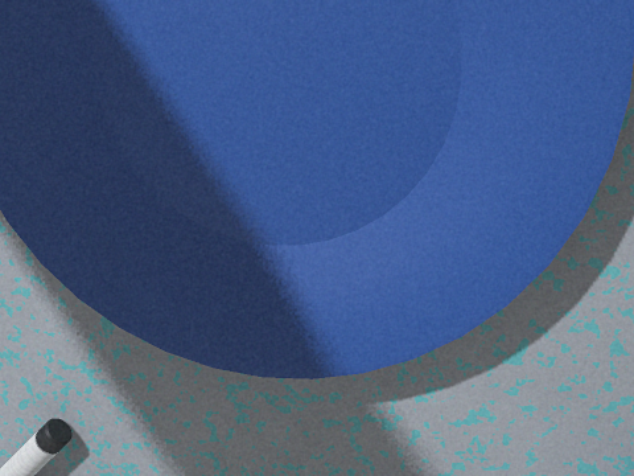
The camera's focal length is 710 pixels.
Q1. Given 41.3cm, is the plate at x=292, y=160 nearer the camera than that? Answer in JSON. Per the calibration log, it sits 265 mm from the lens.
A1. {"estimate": true}

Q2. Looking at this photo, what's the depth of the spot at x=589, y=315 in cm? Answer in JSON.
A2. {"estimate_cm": 27.4}

